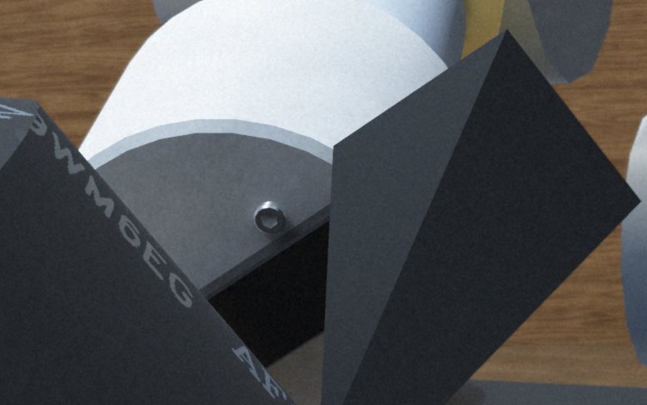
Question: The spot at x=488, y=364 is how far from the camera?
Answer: 406.1 centimetres

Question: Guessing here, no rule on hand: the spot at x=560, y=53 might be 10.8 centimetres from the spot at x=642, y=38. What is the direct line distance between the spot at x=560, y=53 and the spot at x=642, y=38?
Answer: 353.7 centimetres

